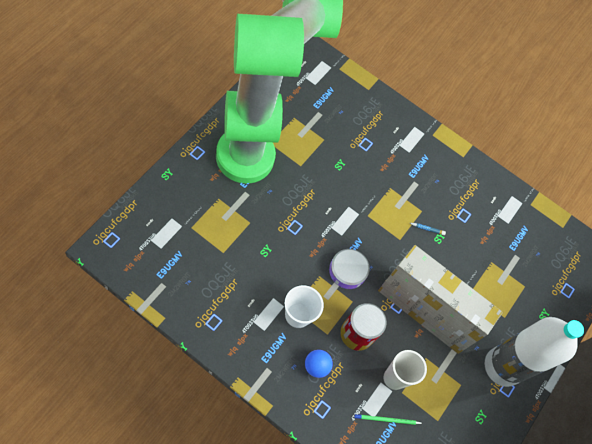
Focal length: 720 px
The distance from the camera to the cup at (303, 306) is 1.6 m.
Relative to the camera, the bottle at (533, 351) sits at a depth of 1.4 m.
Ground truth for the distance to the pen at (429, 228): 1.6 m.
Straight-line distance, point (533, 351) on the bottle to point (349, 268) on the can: 0.4 m.
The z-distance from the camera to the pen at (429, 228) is 1.6 m.
